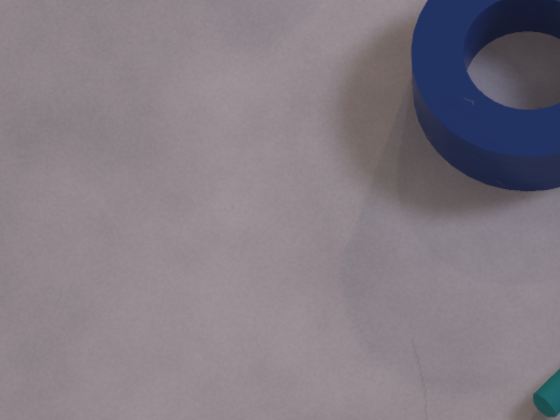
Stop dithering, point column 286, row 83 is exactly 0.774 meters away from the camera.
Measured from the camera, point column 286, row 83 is 0.774 meters away.
